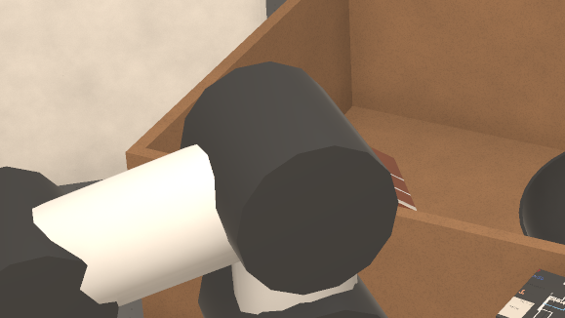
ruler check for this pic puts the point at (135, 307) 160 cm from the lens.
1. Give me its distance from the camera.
160 cm
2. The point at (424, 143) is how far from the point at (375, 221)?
63.1 cm
